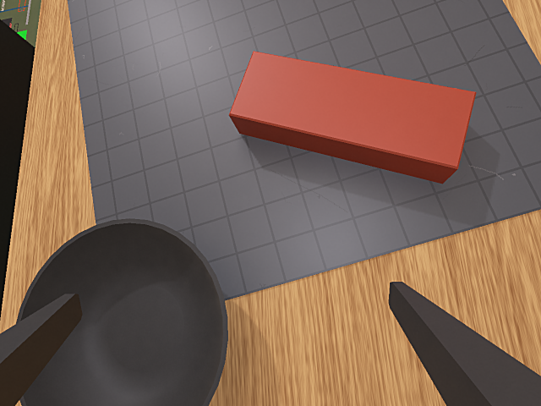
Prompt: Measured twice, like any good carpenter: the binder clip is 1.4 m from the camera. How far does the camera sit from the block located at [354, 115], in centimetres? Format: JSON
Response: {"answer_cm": 22.4}

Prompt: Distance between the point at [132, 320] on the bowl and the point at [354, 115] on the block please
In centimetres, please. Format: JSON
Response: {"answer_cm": 20.8}

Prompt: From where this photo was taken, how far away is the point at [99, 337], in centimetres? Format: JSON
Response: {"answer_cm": 24.5}

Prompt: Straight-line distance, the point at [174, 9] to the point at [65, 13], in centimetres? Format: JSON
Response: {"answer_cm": 11.5}

